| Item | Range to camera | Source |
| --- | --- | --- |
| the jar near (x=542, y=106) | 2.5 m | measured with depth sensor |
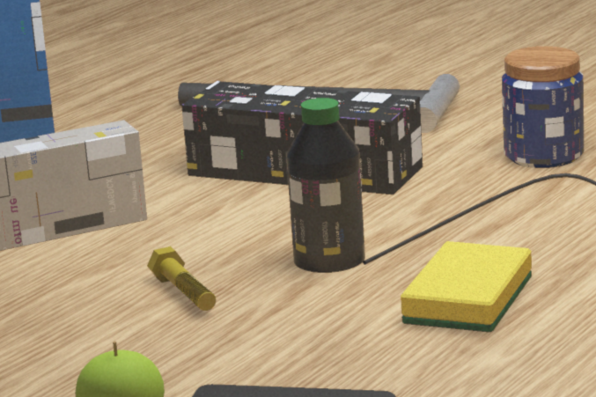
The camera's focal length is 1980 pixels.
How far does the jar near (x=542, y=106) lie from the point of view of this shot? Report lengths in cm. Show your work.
Distance = 250.0 cm (given)
No estimate is needed, so the answer is 250.0 cm.
